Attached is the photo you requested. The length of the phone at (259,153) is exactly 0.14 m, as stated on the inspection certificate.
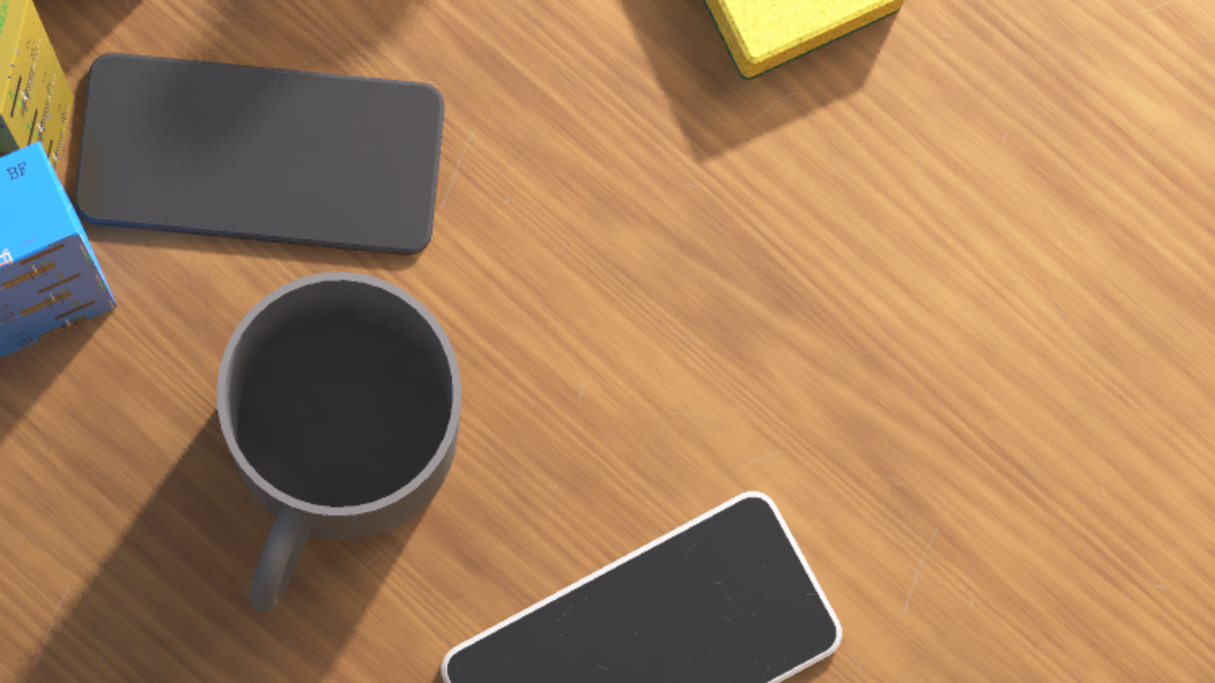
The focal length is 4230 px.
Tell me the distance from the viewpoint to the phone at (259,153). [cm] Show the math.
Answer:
Actual size = 14.0 cm (your figure)
Endpoints: (81, 135), (439, 171)
Size in the image = sqrt((439 - 81)**2 + (171 - 135)**2) = 360 px
Distance from the camera = focal length * actual size / size in the image = 4230 * 14.0 / 360 = 164.5 cm
